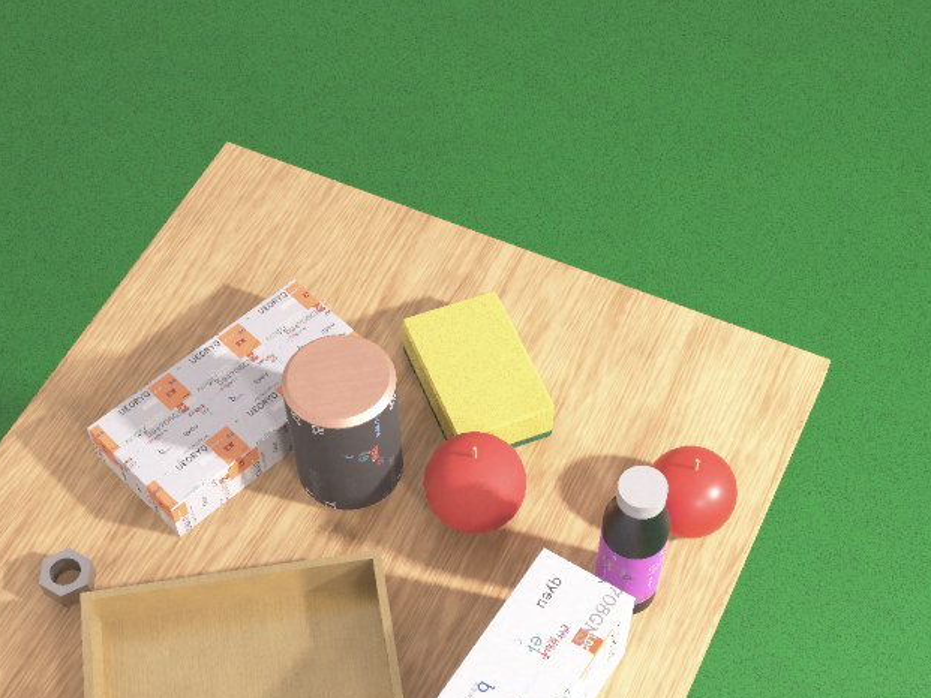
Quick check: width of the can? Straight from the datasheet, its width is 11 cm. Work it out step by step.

True span = 11.0 cm (as stated)
No estimate is needed, so the answer is 11.0 cm.
